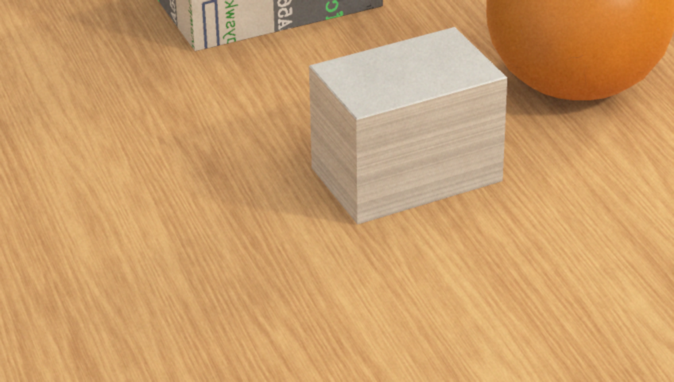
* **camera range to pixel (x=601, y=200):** 78.2 cm
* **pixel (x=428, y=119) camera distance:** 75.7 cm
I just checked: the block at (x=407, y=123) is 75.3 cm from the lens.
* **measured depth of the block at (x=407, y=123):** 75.3 cm
